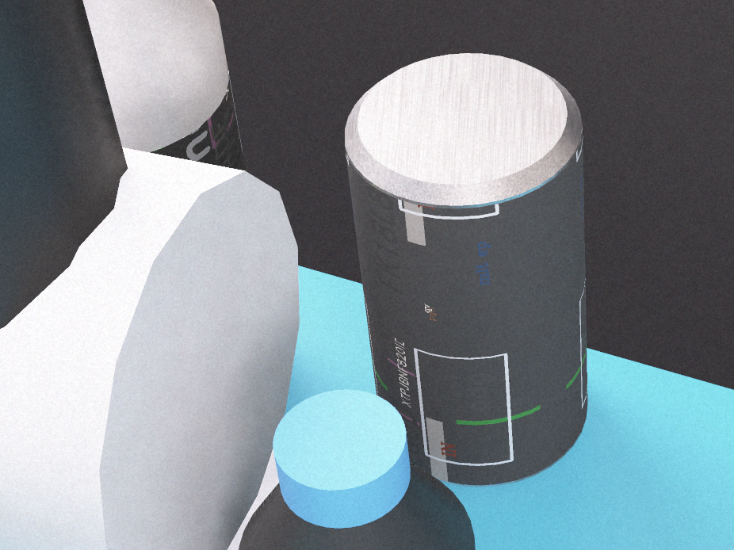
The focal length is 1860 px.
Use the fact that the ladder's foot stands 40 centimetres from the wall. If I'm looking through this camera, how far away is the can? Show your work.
Real size ≈ 6.4 cm
Edge pixels: (360, 272), (584, 268)
Size in pixels = √((584 - 360)² + (272 - 268)²) = 224 px
Depth = focal length × real size / size in pixels = 1860 × 6.4 / 224 = 53.1 cm
